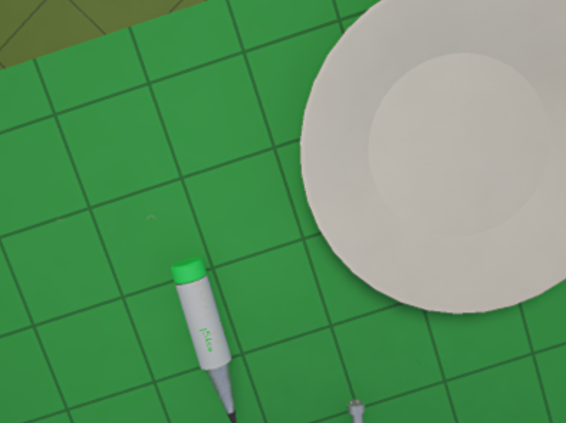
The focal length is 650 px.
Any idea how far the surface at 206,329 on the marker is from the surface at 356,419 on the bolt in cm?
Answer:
9.6 cm
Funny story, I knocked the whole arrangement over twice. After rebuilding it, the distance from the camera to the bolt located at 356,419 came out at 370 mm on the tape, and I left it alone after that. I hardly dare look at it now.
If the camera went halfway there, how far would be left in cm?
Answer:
18.5 cm
